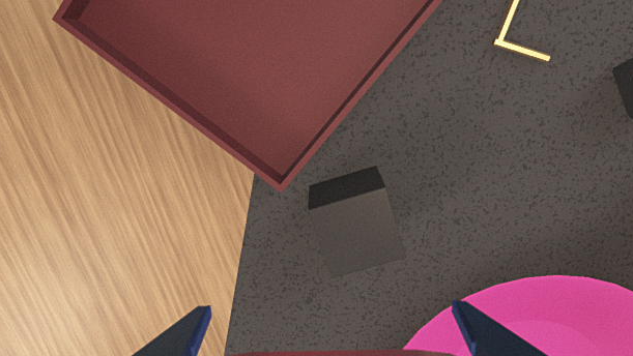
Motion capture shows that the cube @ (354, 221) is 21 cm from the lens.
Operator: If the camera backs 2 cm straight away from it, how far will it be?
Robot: That would be 23 cm.
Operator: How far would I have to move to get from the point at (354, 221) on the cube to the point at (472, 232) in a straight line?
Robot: The point at (354, 221) on the cube and the point at (472, 232) are 7.9 cm apart.
